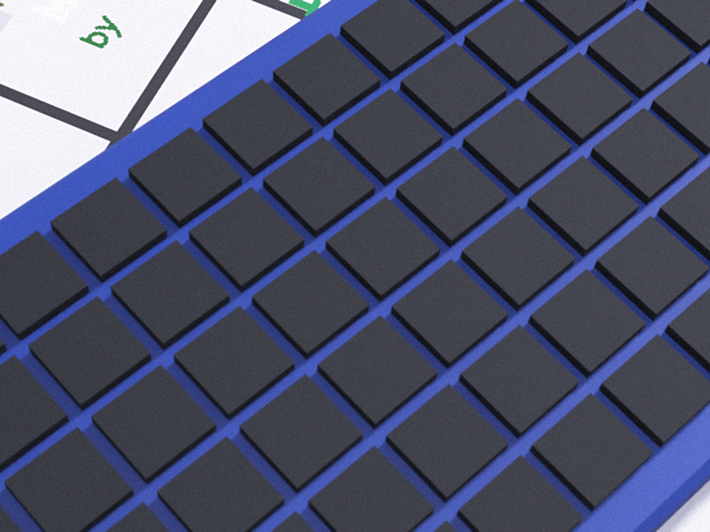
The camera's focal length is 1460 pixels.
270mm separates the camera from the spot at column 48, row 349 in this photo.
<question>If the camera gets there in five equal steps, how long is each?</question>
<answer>54mm</answer>
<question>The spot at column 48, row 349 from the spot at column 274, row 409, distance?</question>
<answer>43mm</answer>
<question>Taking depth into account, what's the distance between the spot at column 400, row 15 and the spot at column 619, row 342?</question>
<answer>87mm</answer>
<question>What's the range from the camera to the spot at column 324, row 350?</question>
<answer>276mm</answer>
